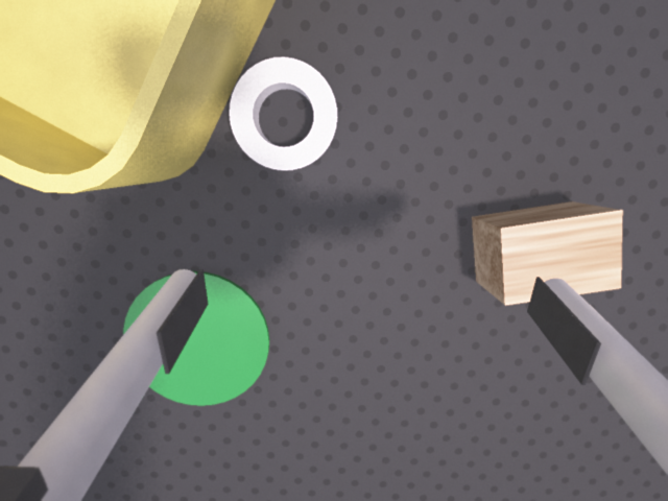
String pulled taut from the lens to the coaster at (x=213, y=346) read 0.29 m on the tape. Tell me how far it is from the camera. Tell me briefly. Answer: It's 0.29 m away.
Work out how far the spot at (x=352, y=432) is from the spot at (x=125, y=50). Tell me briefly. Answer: 0.315 m
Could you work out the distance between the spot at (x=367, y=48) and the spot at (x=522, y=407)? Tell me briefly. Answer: 0.291 m
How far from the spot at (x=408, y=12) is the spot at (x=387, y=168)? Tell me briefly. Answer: Straight line: 0.097 m.
